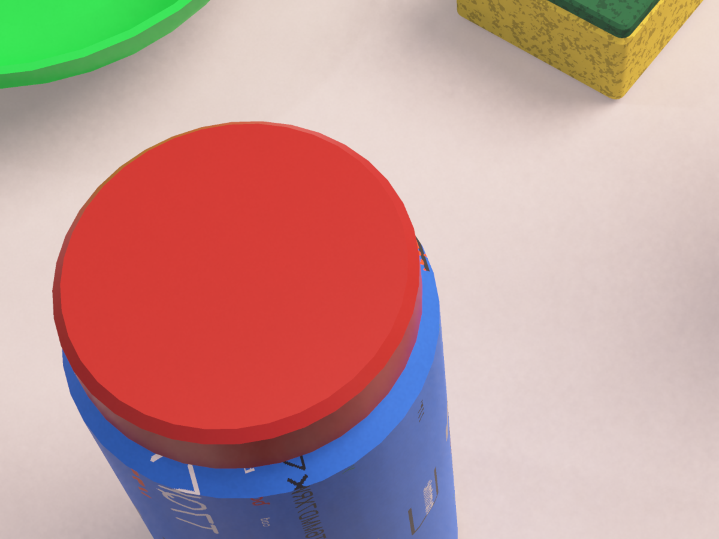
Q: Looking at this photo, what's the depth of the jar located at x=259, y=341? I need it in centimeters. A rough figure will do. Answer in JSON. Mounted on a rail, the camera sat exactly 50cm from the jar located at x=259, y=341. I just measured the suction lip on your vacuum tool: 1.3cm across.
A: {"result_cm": 50}
